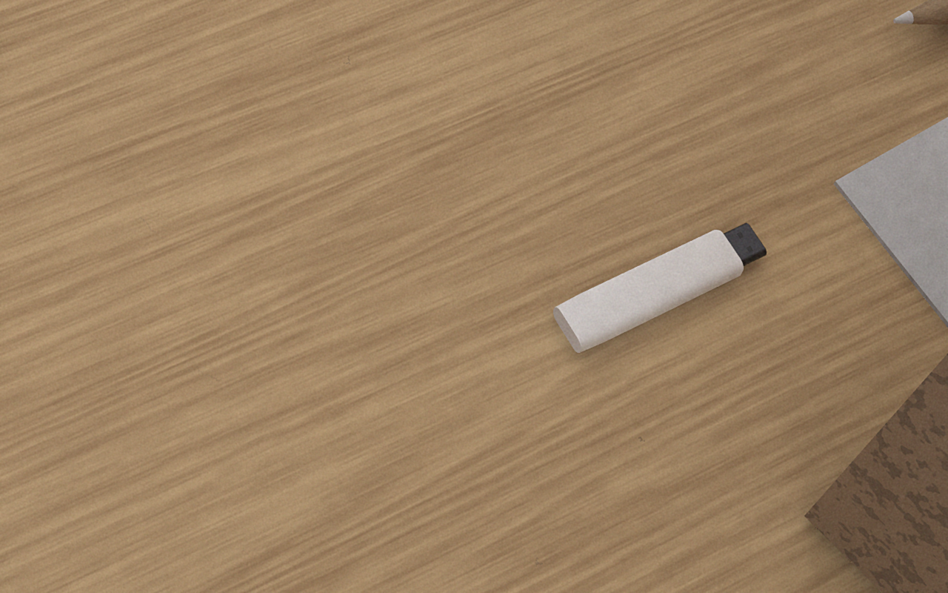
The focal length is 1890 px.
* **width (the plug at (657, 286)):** 1.1 cm
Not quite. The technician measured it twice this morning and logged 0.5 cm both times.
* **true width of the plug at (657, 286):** 0.5 cm
